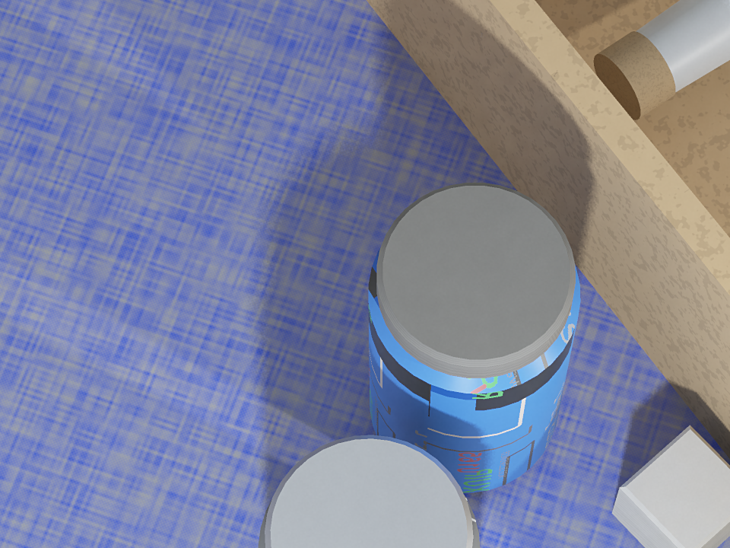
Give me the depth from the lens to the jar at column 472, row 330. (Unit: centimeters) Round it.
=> 83 cm
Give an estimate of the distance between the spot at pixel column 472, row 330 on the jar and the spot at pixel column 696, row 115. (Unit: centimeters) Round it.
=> 22 cm
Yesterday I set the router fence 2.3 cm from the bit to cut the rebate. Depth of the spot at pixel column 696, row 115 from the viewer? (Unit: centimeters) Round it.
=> 101 cm
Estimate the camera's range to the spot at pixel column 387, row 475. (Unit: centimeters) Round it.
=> 84 cm
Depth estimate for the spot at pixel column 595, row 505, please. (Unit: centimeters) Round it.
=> 96 cm
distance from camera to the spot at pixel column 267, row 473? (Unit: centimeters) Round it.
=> 96 cm
